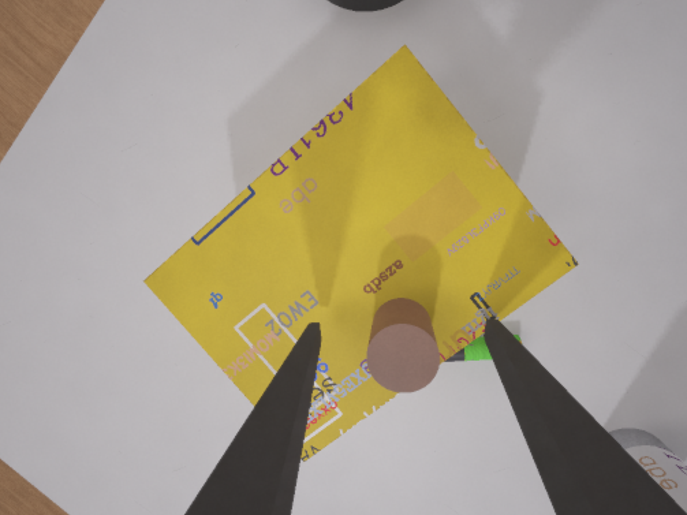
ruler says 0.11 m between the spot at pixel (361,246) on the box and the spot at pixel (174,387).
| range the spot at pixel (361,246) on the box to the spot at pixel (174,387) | 0.11 m |
